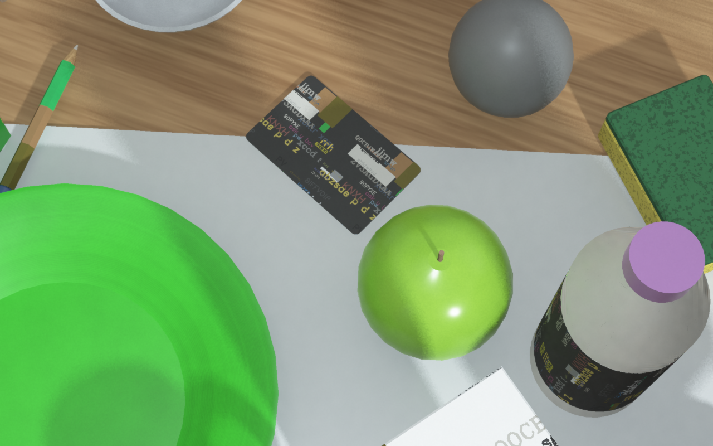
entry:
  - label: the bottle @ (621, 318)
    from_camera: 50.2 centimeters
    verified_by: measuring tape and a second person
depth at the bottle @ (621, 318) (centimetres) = 50.2
